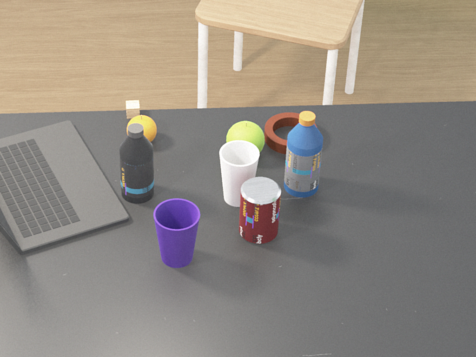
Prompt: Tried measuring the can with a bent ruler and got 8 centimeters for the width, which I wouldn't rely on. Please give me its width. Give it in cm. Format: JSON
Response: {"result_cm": 7}

